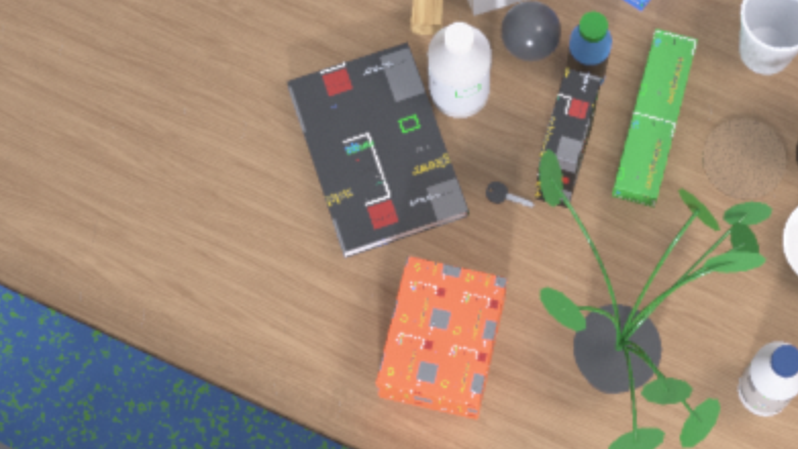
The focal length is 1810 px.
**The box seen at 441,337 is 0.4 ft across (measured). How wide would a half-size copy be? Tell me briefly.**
It works out to 0.2 ft.

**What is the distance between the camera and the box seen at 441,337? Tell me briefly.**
The box seen at 441,337 sits 6.9 ft from the camera.

